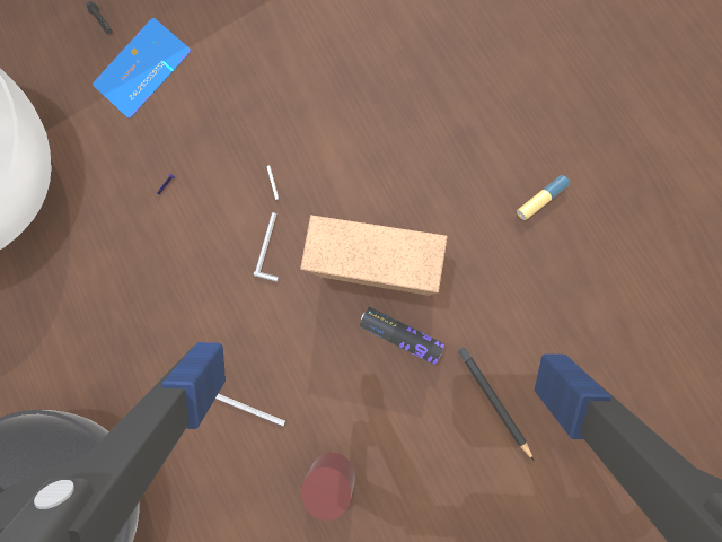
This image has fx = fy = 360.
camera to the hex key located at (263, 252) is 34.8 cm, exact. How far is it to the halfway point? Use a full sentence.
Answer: Going by the figure you gave, it's 17.4 cm.
